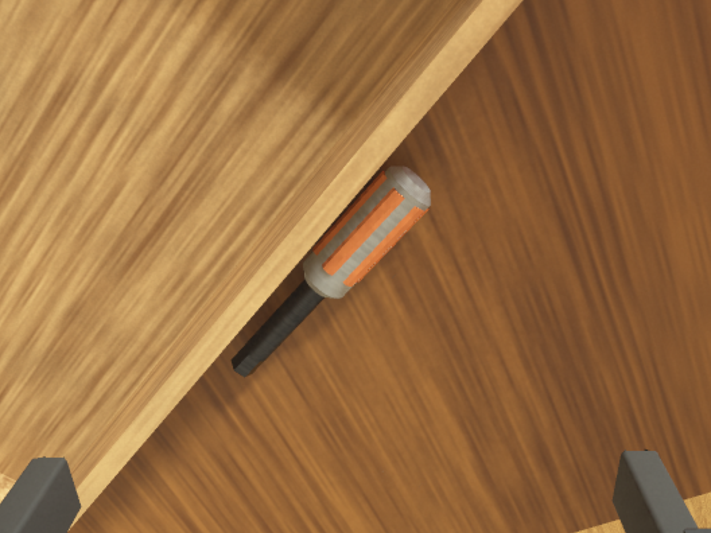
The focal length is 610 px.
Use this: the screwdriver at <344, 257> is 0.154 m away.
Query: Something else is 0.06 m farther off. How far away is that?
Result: 0.214 m
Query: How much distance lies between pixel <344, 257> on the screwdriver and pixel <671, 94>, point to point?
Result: about 0.091 m
